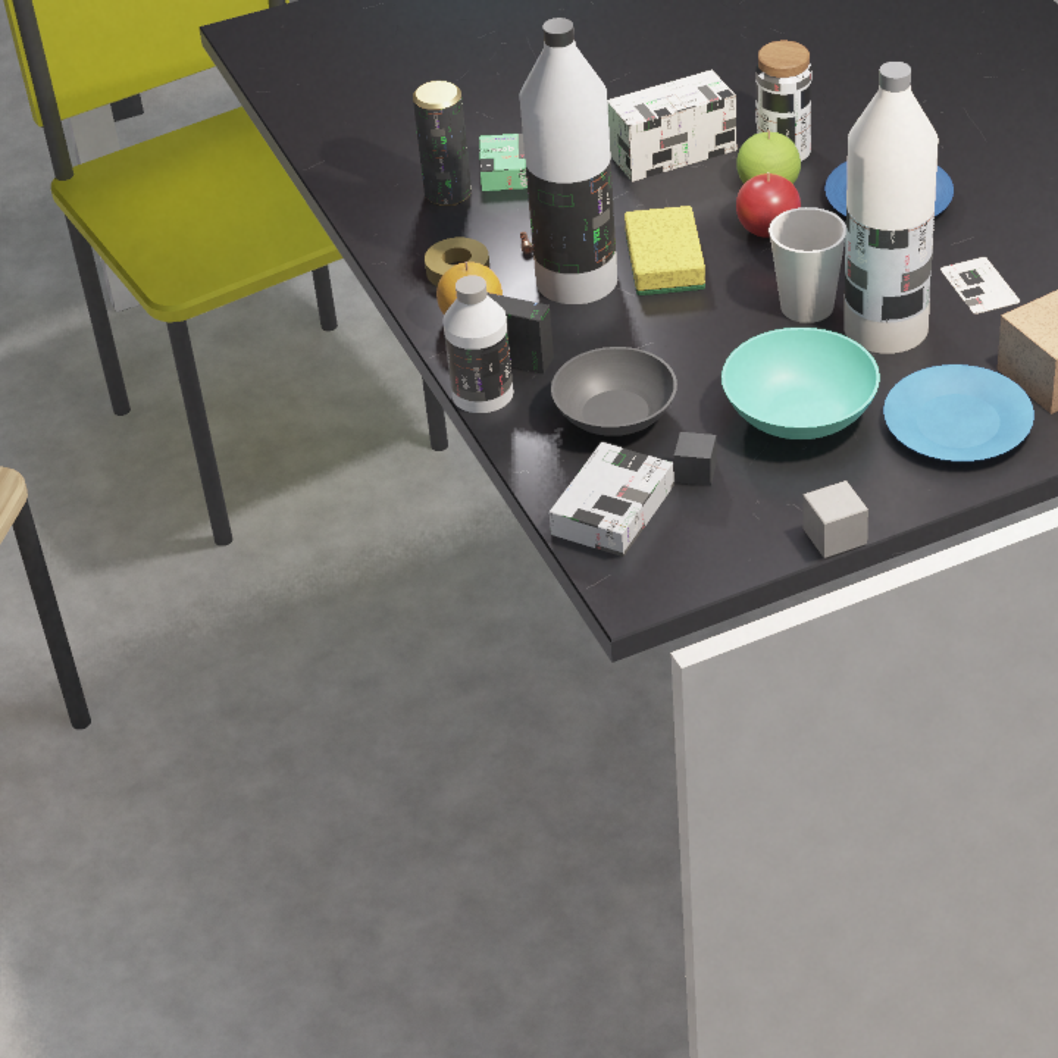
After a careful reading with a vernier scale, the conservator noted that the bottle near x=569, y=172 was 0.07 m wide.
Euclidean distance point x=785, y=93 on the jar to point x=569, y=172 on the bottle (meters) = 0.27
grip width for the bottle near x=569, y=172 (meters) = 0.07
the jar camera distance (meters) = 2.15
